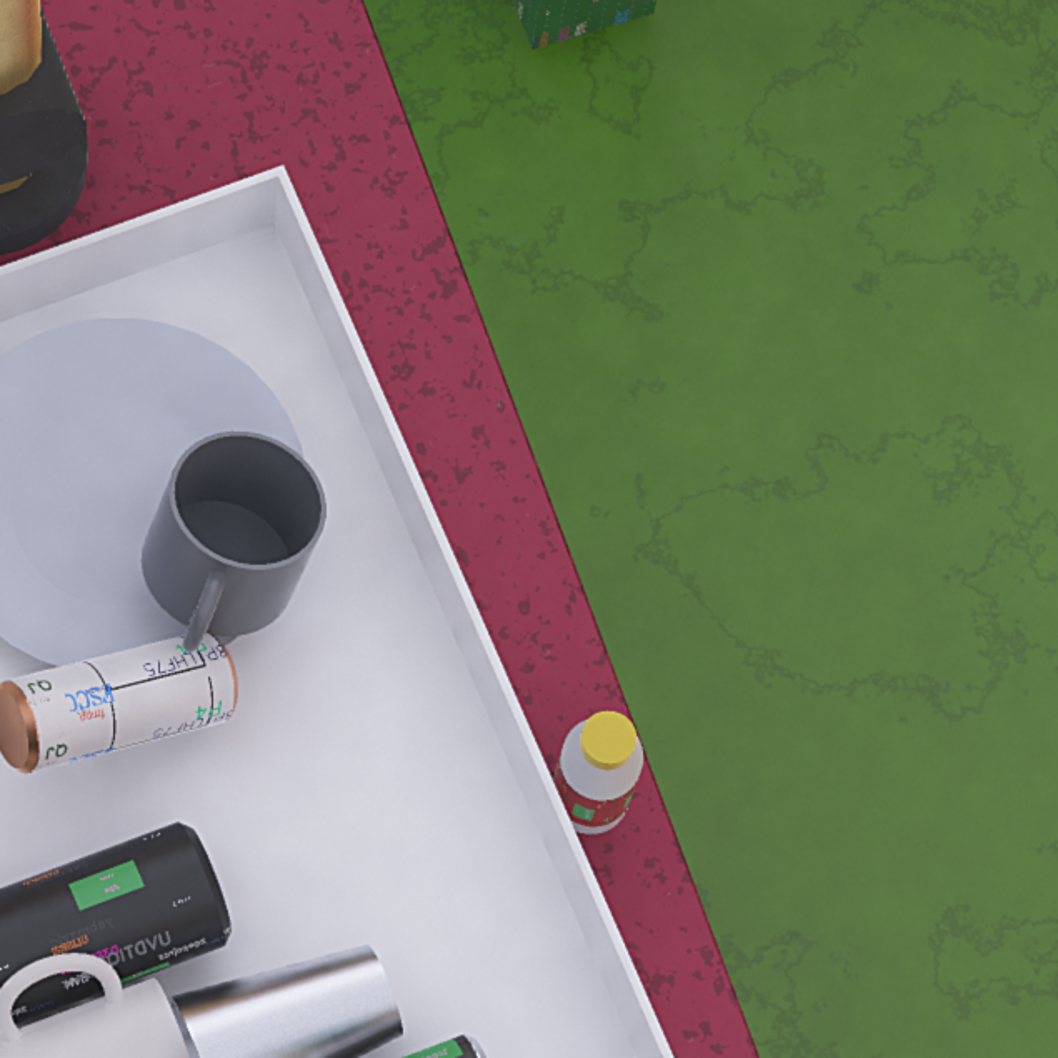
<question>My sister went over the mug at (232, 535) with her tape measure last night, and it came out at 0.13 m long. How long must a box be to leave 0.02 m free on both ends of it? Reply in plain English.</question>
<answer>Going by the figure you gave, it's 0.17 m.</answer>
